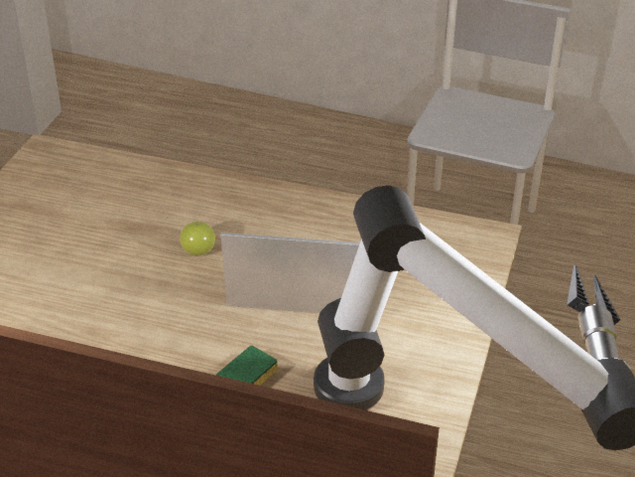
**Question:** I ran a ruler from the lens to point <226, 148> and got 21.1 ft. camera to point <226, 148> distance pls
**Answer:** 21.1 ft

